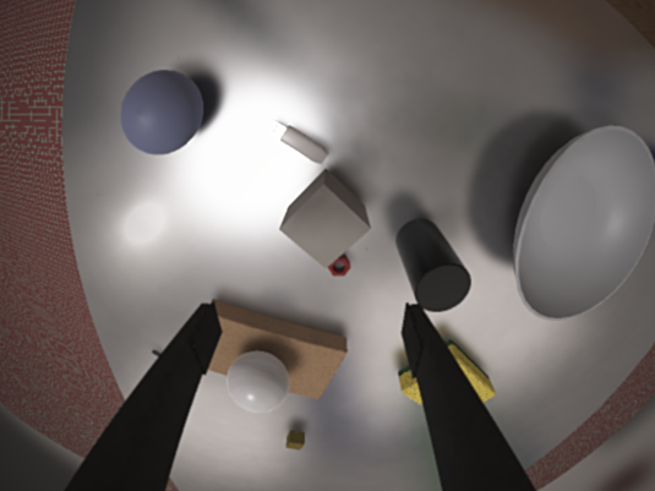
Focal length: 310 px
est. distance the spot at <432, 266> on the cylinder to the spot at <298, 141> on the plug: 11.7 cm
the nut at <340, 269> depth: 24.9 cm
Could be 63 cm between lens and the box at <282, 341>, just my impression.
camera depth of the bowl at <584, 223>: 22.3 cm
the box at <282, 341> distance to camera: 26.6 cm
